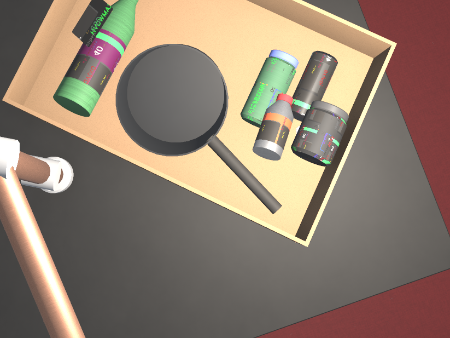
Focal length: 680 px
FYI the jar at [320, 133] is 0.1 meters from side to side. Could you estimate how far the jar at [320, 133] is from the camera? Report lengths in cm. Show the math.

Physical span = 10.0 cm (from the question)
Endpoints: (301, 124), (340, 141)
Span in the image = sqrt((340 - 301)^2 + (141 - 124)^2) = 43 px
Depth = focal length * physical span / span in the image = 680 * 10.0 / 43 = 158.1 cm
